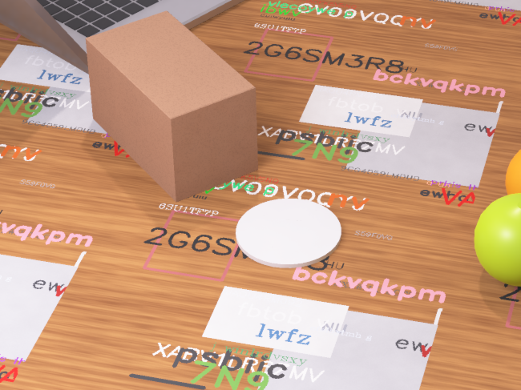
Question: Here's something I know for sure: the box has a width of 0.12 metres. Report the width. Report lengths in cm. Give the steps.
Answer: True size = 12.0 cm (as stated)
So the width is 12.0 cm.
